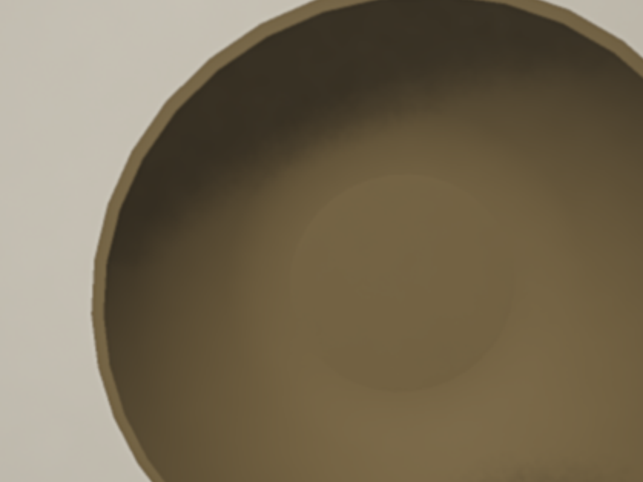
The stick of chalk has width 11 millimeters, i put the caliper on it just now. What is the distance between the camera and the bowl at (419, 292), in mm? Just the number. 212
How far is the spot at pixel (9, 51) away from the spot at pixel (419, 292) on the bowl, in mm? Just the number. 135
